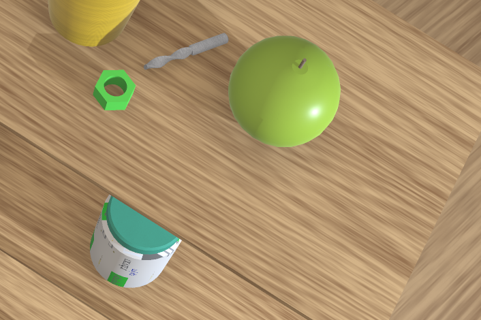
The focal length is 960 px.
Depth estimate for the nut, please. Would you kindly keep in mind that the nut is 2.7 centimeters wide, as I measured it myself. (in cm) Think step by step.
True size = 2.7 cm (given)
Edges: (97, 81), (130, 98)
Size in the image = √((130 − 97)² + (98 − 81)²) = 37 px
Distance from the camera = focal length × true size ÷ size in the image = 960 × 2.7 ÷ 37 = 70.1 cm
